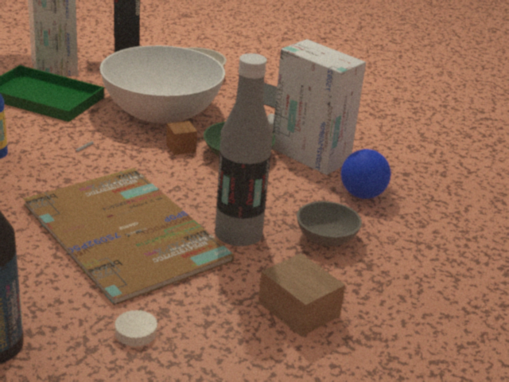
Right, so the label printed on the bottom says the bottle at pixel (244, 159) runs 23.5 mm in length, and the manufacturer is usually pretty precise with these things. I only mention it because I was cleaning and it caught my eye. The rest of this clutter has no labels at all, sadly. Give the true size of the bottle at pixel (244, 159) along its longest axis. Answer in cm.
It looks closer to 23.5 cm, so I'd double-check that 23.5 mm.
